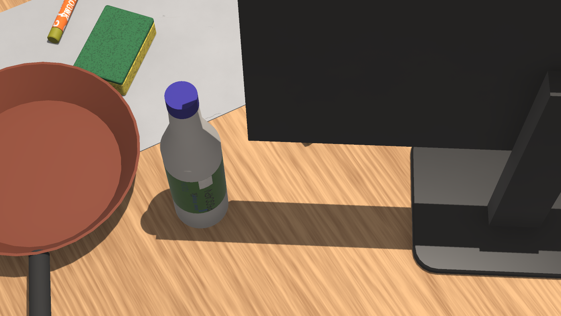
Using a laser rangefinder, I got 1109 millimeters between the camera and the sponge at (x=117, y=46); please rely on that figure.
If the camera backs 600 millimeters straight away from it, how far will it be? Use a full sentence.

Going by the figure you gave, it's 1709 millimeters.

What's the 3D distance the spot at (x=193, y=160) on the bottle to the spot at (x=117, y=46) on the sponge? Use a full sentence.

In the real scene, the spot at (x=193, y=160) on the bottle and the spot at (x=117, y=46) on the sponge are separated by 269 millimeters, point to point.

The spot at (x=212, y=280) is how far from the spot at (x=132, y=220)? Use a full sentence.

Measured in 3D, the distance from the spot at (x=132, y=220) to the spot at (x=212, y=280) is 116 millimeters.

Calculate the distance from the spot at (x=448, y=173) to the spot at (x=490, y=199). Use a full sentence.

A straight line from the spot at (x=448, y=173) to the spot at (x=490, y=199) would be 59 millimeters long.

